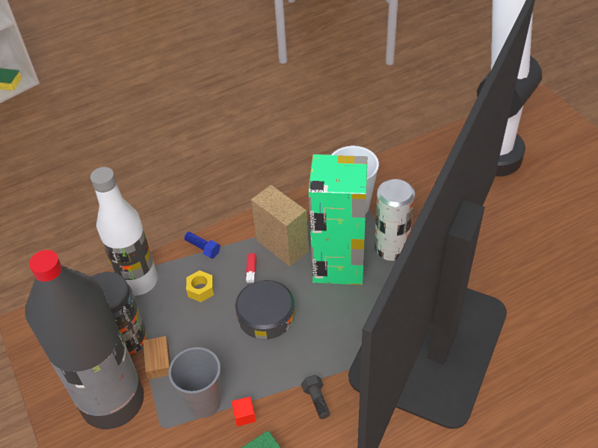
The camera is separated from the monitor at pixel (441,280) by 89.9 cm.
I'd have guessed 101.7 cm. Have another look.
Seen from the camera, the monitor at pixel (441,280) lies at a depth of 89.9 cm.
